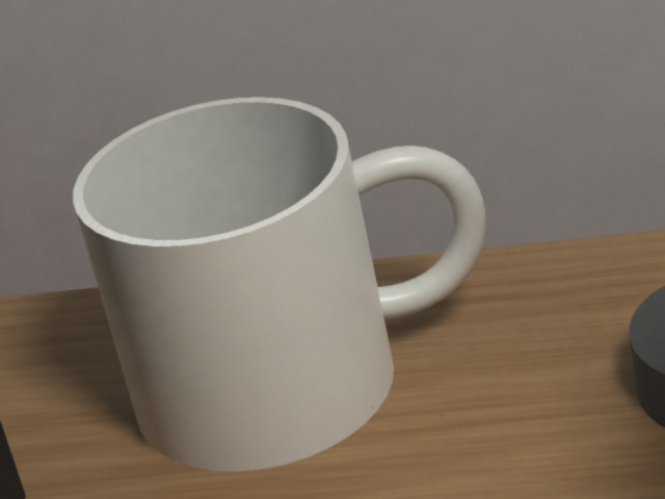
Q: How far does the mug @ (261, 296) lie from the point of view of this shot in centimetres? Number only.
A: 57.8
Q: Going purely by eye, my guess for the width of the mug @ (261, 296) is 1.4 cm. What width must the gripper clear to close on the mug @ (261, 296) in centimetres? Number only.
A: 11.7
